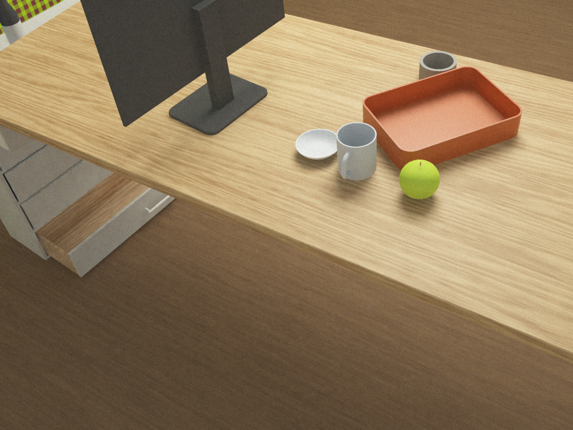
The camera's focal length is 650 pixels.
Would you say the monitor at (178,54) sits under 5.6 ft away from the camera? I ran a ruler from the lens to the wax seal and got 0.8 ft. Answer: Yep.
